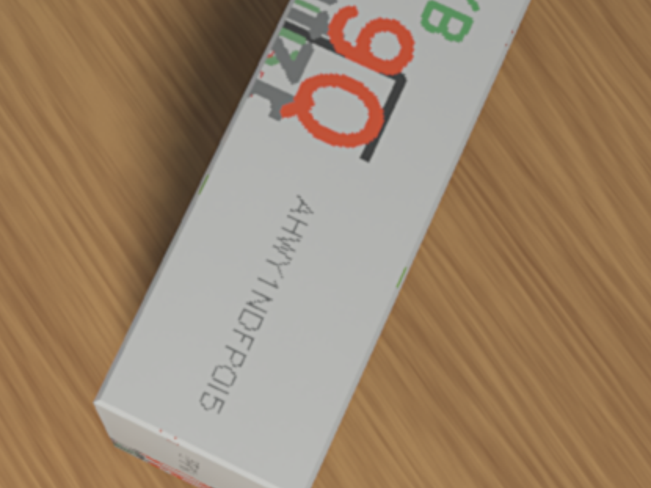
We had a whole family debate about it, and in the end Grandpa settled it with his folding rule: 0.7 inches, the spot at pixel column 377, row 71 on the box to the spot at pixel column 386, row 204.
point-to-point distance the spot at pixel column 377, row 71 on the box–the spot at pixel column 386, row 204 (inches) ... 0.7
